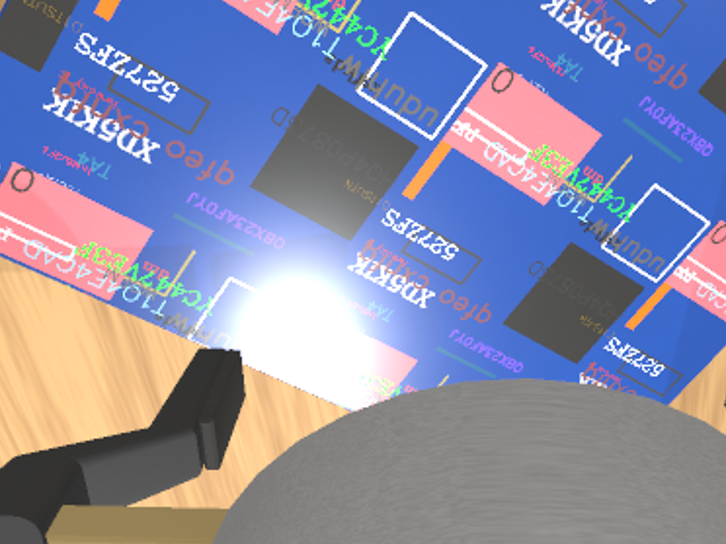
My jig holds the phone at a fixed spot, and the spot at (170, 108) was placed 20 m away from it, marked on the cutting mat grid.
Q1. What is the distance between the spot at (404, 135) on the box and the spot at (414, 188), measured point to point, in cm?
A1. 1.6 cm

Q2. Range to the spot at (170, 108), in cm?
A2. That 20 m doesn't fit this picture. I'd estimate 20 cm.

